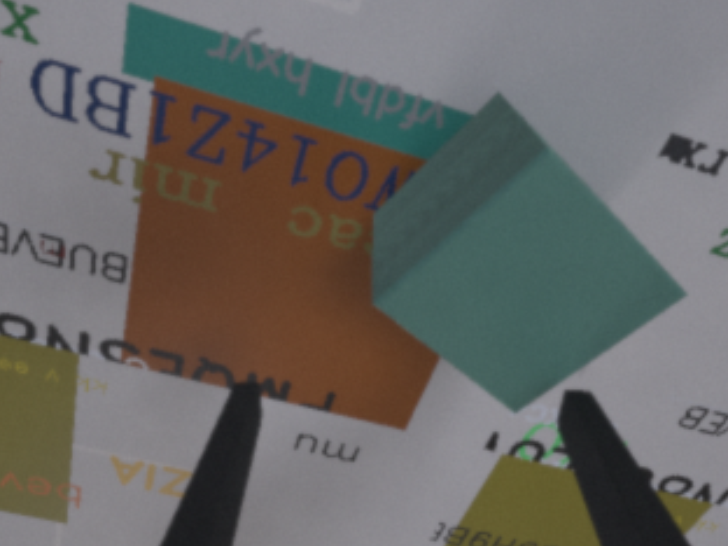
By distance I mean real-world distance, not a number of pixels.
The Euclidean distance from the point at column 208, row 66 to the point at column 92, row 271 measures 71 millimetres.
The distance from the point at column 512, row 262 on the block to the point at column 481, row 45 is 55 millimetres.
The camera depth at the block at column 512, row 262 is 104 millimetres.
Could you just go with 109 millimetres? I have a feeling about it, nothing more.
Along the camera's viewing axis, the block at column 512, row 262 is 104 millimetres out.
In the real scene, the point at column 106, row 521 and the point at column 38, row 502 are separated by 26 millimetres, point to point.
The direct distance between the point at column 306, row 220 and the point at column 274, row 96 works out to 34 millimetres.
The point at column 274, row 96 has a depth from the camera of 132 millimetres.
